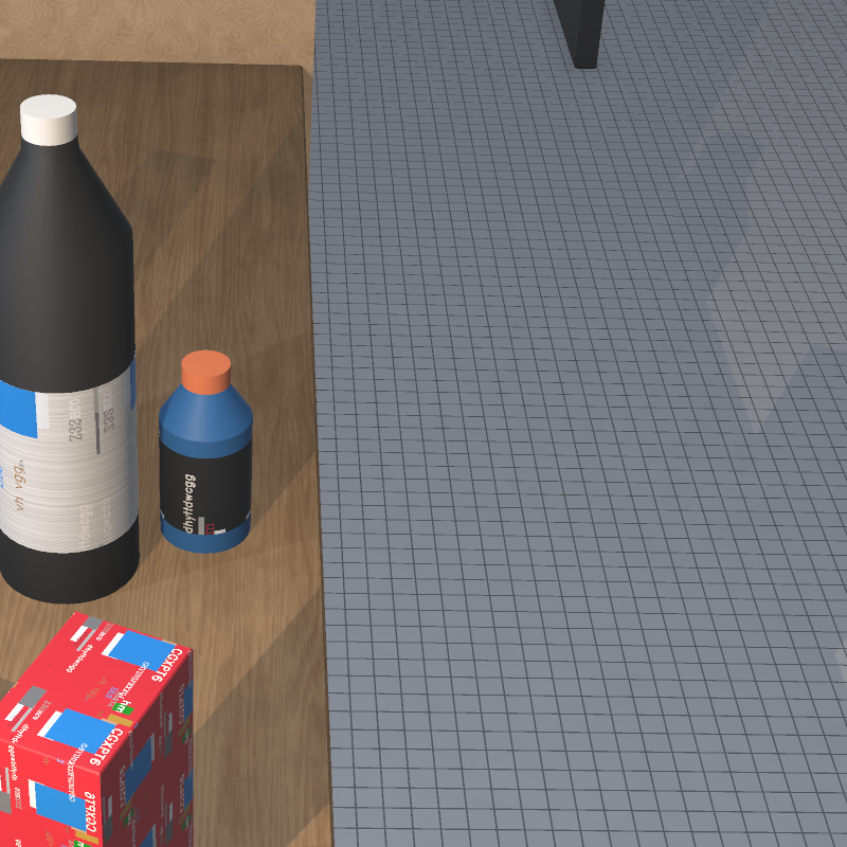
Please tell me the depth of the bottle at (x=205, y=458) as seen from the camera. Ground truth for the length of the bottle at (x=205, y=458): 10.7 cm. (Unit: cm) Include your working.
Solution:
Physical size = 10.7 cm, as given
Endpoints: (205, 350), (205, 553)
Apparent size = 553 - 350 = 203 px
Focal length ~ 1920 px
Depth = focal length * physical size / apparent size = 1920 * 10.7 / 203 = 101.2 cm
